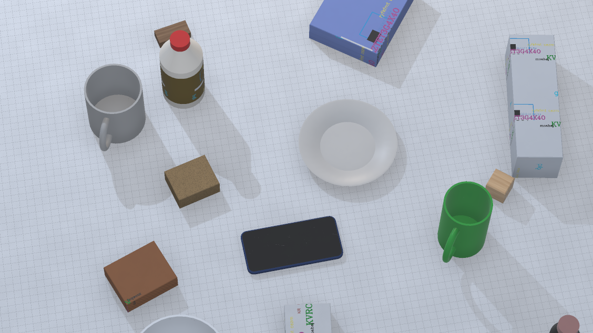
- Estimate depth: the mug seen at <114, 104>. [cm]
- Its depth is about 294 cm.
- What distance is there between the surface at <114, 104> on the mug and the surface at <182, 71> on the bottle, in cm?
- About 15 cm apart.
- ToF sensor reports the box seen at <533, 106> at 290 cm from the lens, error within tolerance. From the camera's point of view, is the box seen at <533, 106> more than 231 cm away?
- yes
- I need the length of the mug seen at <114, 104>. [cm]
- 12 cm.
